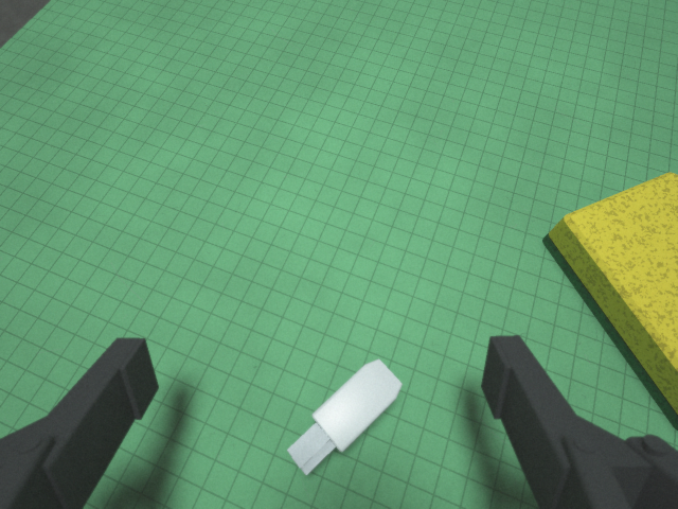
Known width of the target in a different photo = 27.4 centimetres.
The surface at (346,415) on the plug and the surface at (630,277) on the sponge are 12.8 centimetres apart.
